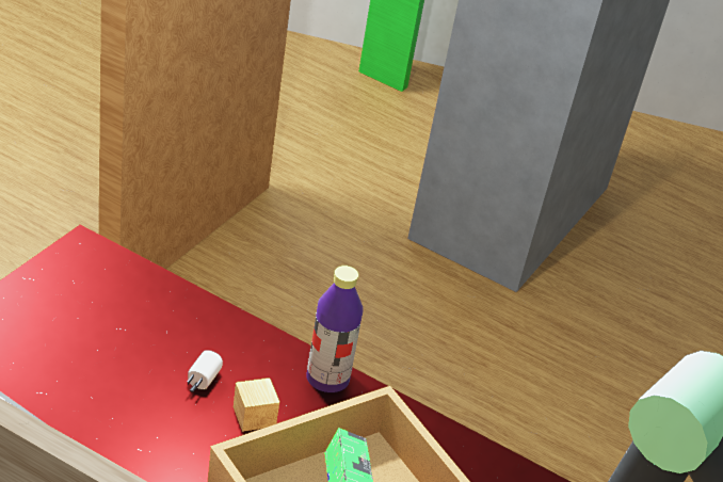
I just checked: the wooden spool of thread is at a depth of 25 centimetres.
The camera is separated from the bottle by 175 centimetres.
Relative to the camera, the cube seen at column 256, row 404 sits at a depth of 172 centimetres.
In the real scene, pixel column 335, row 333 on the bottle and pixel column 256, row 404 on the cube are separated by 14 centimetres, point to point.
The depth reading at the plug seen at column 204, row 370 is 176 centimetres.
